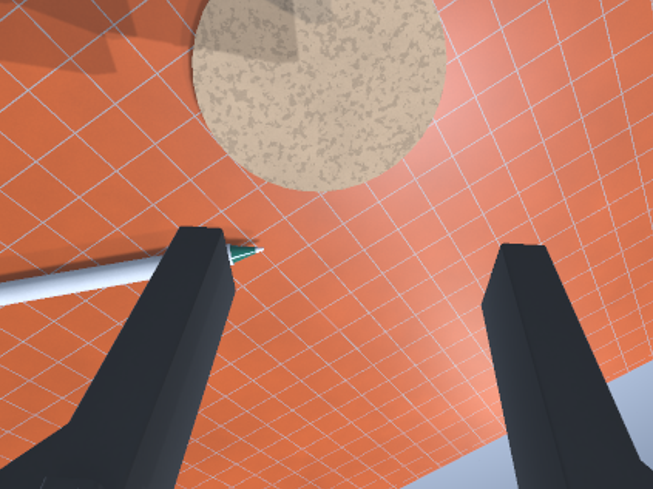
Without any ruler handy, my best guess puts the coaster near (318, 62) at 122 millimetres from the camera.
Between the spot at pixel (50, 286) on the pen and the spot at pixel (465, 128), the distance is 190 millimetres.
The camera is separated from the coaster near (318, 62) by 168 millimetres.
